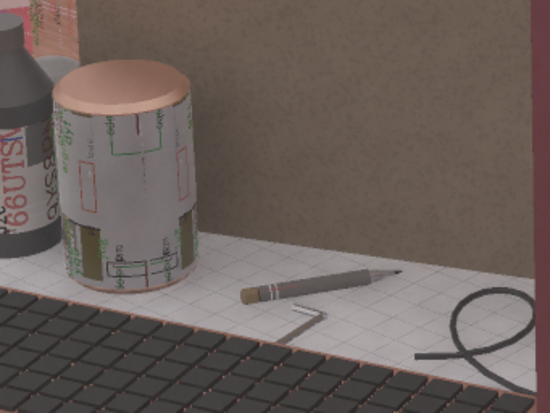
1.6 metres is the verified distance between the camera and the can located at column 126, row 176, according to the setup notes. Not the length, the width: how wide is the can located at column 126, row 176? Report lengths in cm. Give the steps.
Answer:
Depth: about 160.0 cm (as stated)
Edges: (59, 180), (194, 173)
Size in pixels = sqrt((194 - 59)^2 + (180 - 173)^2) = 135 px
Focal length: about 3040 px
Physical size = depth * size in pixels / focal length = 160.0 * 135 / 3040 = 7.1 cm
